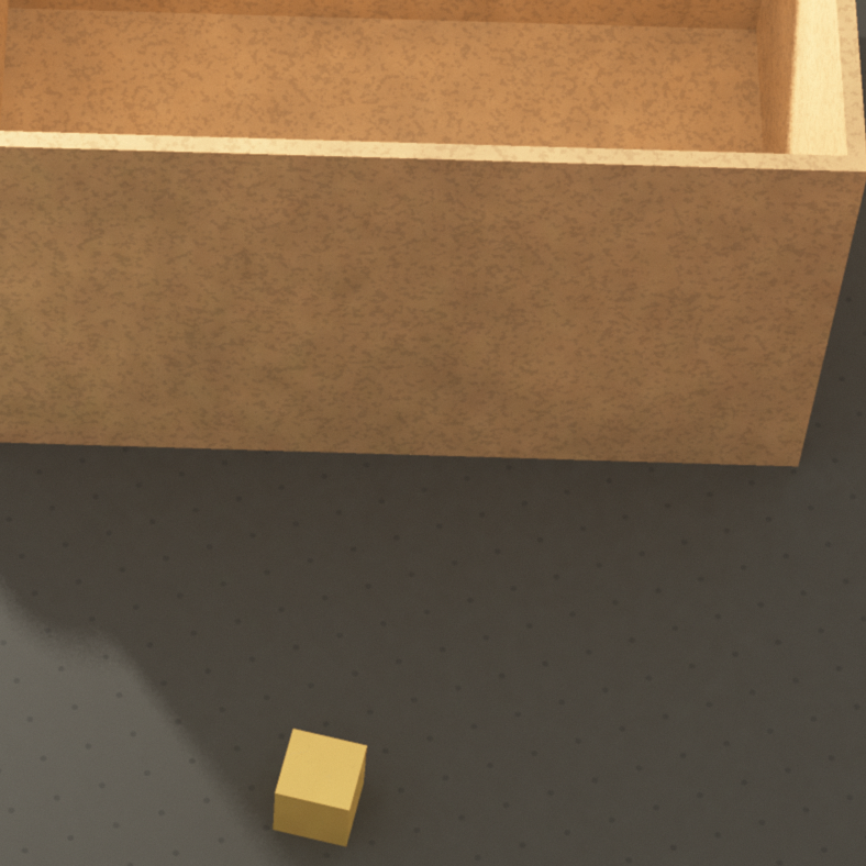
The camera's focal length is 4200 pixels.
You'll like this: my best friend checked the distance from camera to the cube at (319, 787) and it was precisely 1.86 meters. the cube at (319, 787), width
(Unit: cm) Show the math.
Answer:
Distance from the camera = 186.0 cm (your figure)
Edges: (279, 778), (359, 796)
Size in the image = √((359 - 279)² + (796 - 778)²) = 82 px
True size = distance from the camera · size in the image / focal length = 186.0 · 82 / 4200 = 3.6 cm
